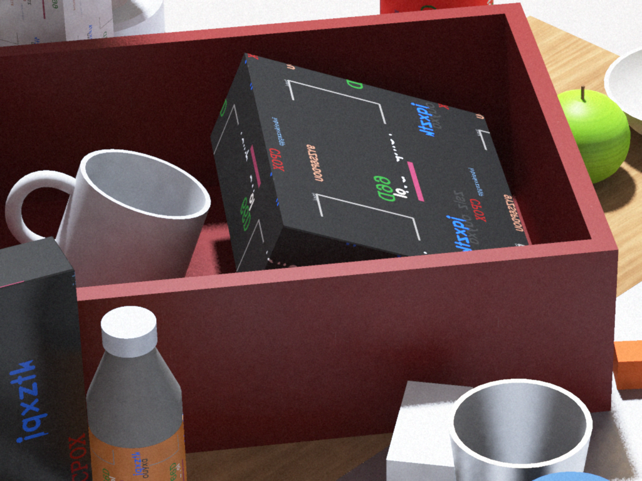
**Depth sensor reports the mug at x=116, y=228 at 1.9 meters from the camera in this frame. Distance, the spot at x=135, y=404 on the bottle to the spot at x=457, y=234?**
0.32 meters

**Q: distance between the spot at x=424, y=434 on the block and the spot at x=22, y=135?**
It comes to 0.46 meters.

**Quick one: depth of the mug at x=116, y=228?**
You said it's 1.9 meters.

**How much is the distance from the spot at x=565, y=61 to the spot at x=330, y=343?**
It comes to 0.53 meters.

